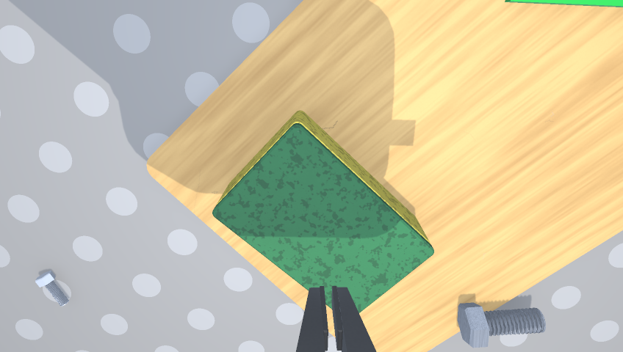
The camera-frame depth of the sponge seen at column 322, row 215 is 0.185 metres.
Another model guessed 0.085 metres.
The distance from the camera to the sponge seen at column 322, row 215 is 0.185 metres.
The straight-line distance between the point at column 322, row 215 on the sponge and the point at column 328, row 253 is 0.022 metres.
